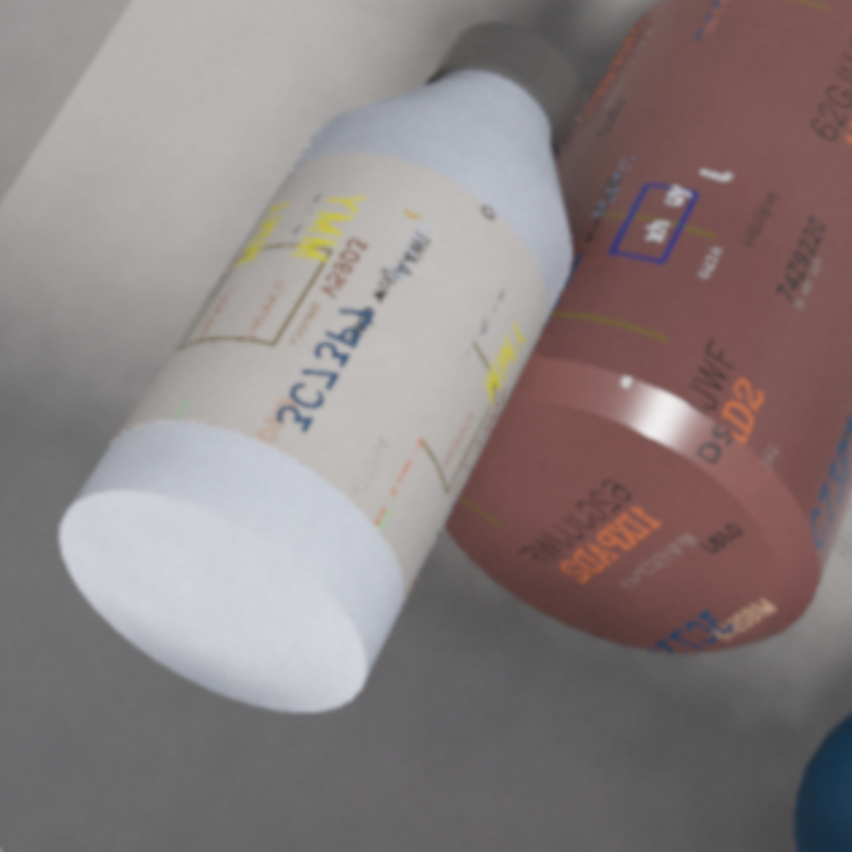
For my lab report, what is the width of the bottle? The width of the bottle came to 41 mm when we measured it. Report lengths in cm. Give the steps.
Real size = 4.1 cm (your figure)
There's nothing to calculate: the width is 4.1 cm.
